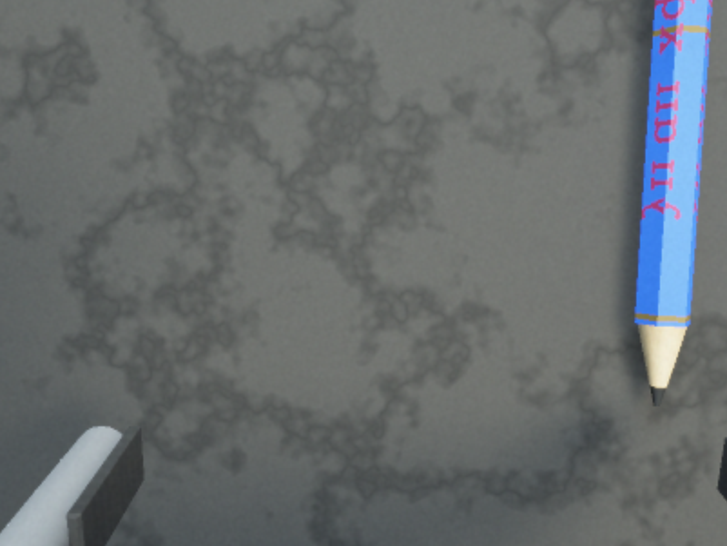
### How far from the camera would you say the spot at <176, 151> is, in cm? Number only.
16.1

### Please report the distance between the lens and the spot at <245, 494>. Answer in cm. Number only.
16.6

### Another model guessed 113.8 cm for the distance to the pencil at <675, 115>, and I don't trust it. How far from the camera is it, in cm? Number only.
15

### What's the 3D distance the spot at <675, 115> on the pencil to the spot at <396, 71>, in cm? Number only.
5.4

